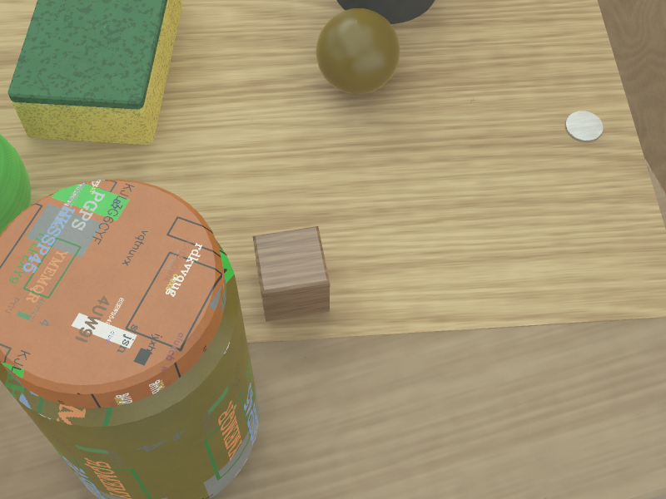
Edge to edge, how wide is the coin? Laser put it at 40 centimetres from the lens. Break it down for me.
Depth = 40.0 cm (from the question)
Edges: (565, 126), (603, 126)
Apparent size = 603 - 565 = 38 px
Focal length ≈ 920 px
Real size = depth · apparent size / focal length = 40.0 · 38 / 920 = 1.7 cm
